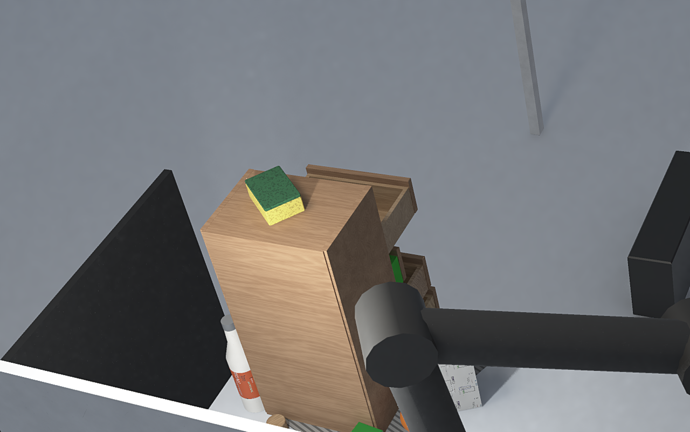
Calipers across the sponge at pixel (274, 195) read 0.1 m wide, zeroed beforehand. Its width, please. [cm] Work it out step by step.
True size: about 10.0 cm (as stated)
There's nothing to calculate: the width is 10.0 cm.
